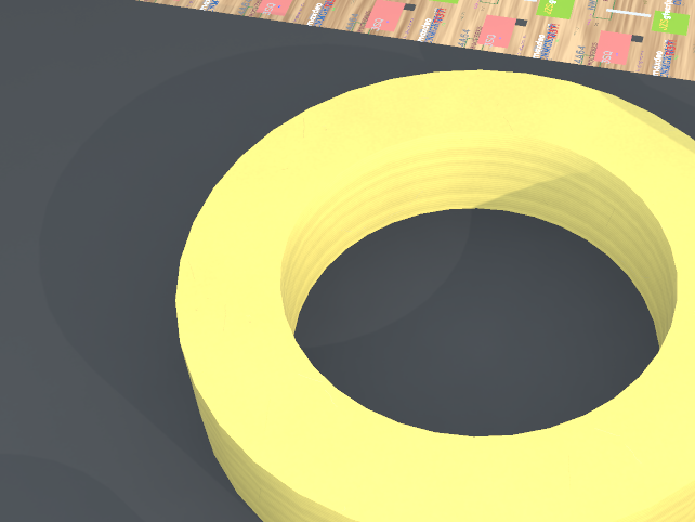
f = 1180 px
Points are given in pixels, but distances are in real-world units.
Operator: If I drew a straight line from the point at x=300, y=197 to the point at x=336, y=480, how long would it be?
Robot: 66mm
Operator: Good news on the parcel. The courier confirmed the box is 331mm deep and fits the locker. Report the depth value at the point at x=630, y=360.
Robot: 239mm
